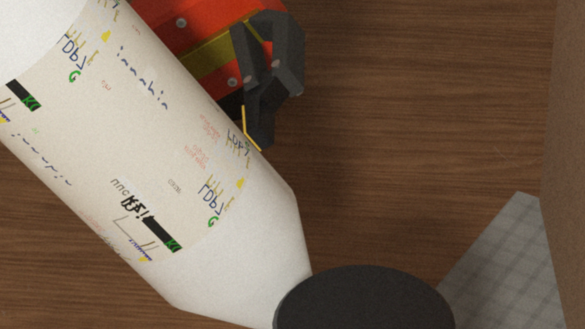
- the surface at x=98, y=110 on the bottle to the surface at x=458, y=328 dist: 30.7 centimeters
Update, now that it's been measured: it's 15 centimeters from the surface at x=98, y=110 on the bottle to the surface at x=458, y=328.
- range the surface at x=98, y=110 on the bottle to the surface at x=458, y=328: 15 centimeters
